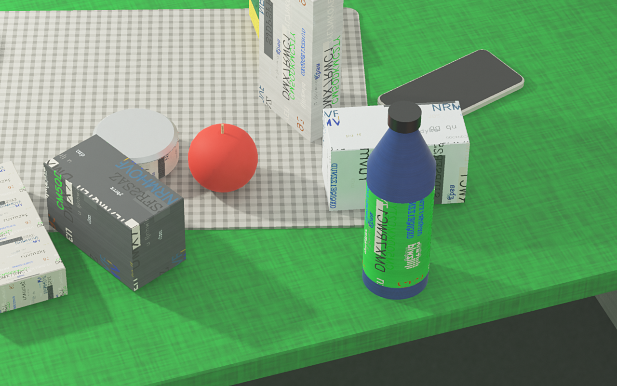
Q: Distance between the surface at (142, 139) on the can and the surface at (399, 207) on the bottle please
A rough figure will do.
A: Approx. 0.3 metres
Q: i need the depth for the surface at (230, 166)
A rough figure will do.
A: Approx. 2 metres
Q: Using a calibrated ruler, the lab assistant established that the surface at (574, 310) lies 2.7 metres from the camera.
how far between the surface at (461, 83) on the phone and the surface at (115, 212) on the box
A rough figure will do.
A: Approx. 0.4 metres
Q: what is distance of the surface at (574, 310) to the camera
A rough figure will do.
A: 2.7 metres
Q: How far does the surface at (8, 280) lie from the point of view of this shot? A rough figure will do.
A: Approx. 1.8 metres
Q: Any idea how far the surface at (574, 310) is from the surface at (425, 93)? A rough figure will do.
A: Approx. 0.7 metres
